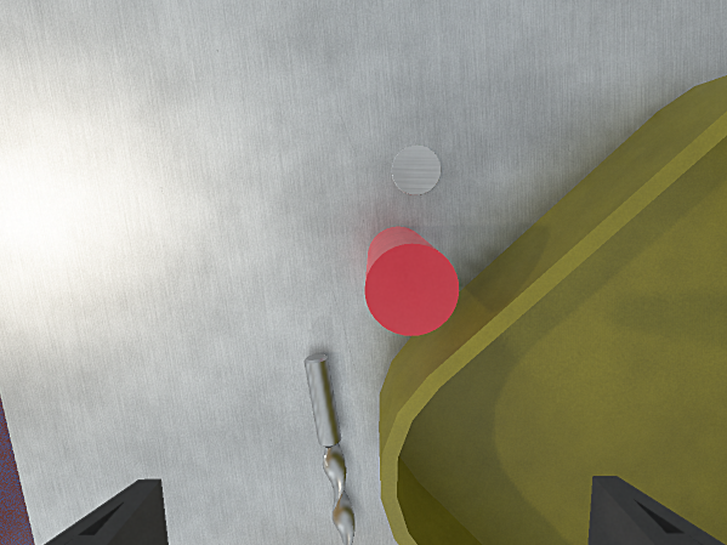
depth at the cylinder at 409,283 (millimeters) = 154
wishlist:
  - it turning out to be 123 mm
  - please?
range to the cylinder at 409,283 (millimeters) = 154
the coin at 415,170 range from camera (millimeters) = 232
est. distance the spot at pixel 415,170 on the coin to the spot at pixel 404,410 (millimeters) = 113
